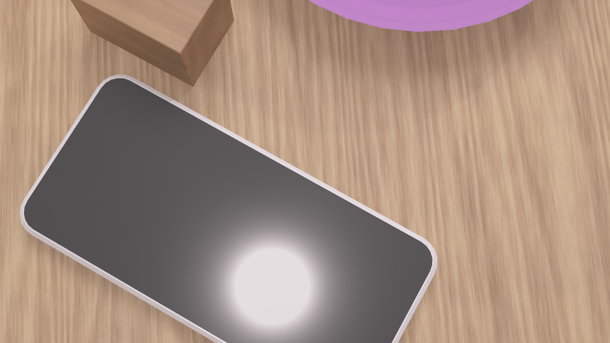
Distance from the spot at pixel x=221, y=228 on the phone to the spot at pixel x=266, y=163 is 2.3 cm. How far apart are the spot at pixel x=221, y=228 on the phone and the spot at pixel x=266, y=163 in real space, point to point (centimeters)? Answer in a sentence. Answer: It's 2.3 cm, as stated.
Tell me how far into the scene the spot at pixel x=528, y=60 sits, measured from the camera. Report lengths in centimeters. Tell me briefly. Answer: 26.9 cm from the camera.
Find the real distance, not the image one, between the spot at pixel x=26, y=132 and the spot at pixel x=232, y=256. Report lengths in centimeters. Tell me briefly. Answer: 7.5 cm
